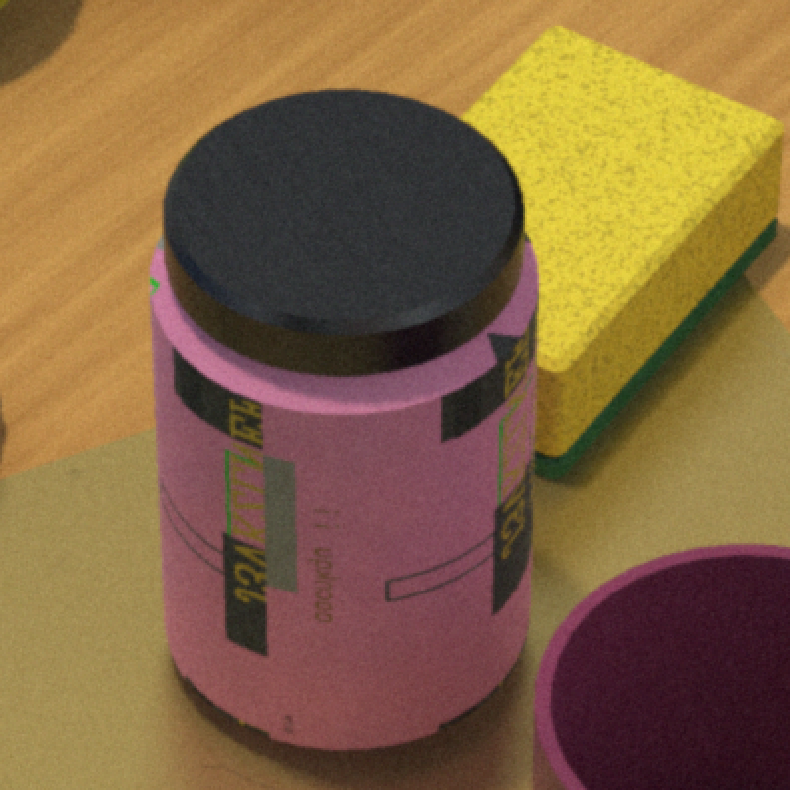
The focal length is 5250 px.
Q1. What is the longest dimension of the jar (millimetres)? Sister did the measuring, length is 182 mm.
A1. 182 mm

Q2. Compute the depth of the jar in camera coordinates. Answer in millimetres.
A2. ~1343 mm

